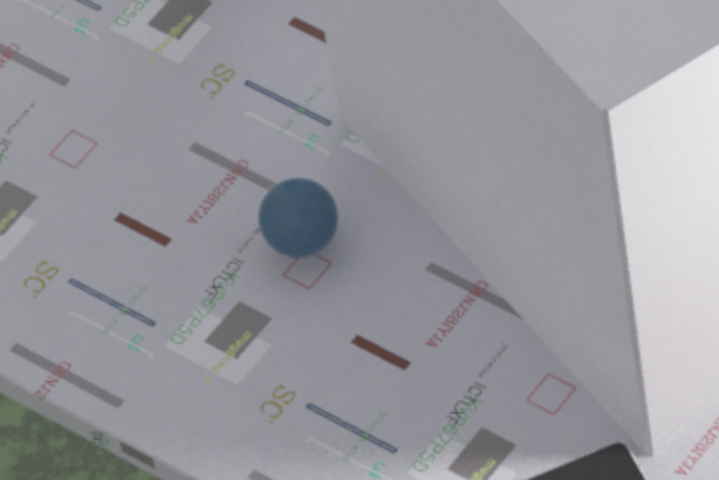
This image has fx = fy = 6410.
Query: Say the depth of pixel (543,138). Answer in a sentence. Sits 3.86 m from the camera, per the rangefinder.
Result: The camera is 3.86 m from pixel (543,138).
